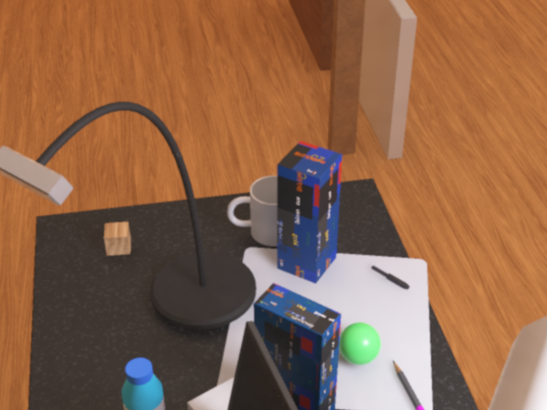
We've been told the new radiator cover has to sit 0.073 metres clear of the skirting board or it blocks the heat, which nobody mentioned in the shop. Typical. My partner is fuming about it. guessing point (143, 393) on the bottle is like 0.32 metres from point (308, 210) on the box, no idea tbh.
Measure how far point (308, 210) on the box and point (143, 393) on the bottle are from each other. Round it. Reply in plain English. Straight-line distance, point (308, 210) on the box to point (143, 393) on the bottle: 0.36 metres.
